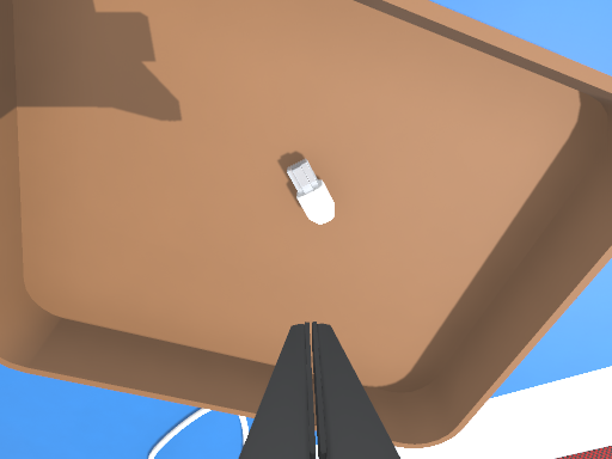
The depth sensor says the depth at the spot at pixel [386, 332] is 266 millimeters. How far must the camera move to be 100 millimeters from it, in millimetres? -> Going by the figure you gave, it's 166 millimeters.
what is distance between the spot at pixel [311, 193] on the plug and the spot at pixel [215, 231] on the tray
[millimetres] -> Straight line: 67 millimeters.
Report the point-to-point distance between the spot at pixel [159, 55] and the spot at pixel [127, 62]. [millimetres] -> Straight line: 16 millimeters.
